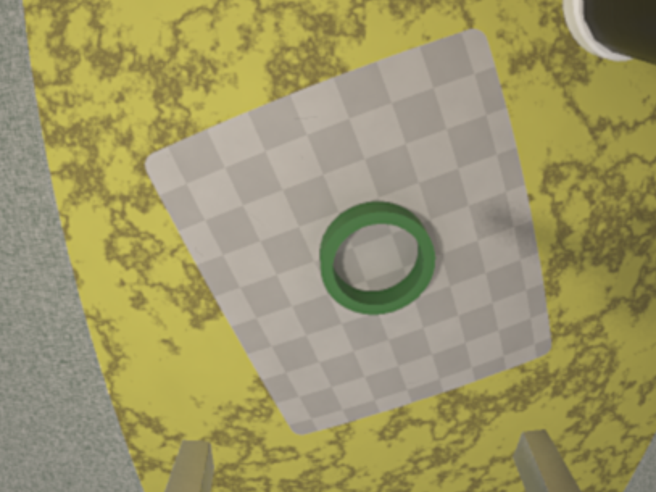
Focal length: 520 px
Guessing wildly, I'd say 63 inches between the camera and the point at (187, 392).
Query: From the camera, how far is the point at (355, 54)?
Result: 14.8 inches
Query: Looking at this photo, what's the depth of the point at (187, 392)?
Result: 20.2 inches
